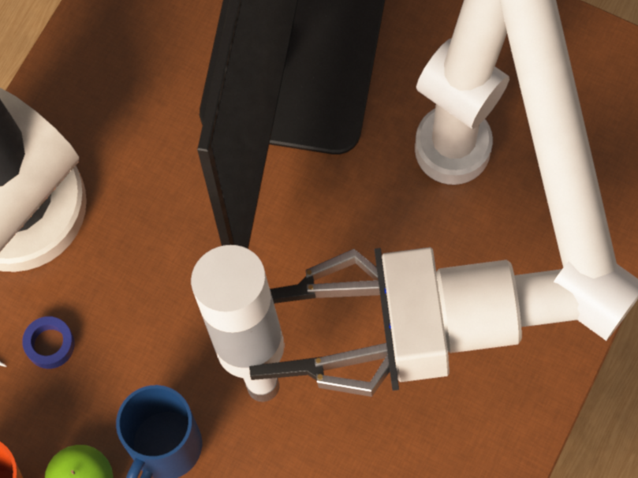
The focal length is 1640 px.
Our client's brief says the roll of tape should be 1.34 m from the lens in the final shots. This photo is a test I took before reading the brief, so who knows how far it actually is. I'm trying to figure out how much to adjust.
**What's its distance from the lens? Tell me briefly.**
1.63 m or so.

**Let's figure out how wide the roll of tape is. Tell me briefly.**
Close to 0.05 m.

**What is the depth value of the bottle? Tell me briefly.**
I'd estimate 1.32 m.

